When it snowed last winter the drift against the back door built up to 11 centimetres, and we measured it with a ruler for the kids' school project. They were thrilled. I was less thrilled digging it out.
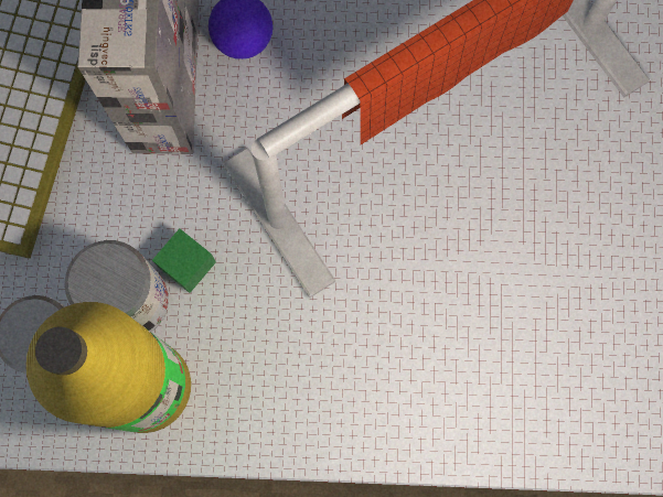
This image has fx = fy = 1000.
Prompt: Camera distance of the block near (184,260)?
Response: approximately 93.3 centimetres

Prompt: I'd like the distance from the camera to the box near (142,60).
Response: approximately 77.8 centimetres

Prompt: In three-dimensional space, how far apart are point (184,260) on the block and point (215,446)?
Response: approximately 17.7 centimetres

